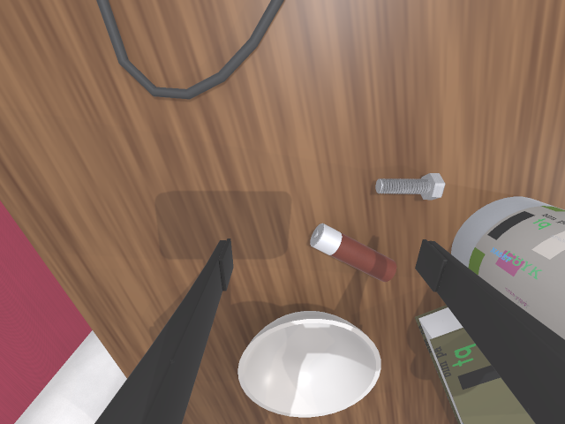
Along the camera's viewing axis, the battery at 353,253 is 135 mm out.
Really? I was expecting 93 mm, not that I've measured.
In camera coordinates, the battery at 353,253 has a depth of 135 mm.
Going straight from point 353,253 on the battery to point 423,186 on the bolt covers 49 mm.
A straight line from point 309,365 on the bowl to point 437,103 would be 183 mm long.
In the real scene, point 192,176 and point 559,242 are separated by 168 mm, point to point.
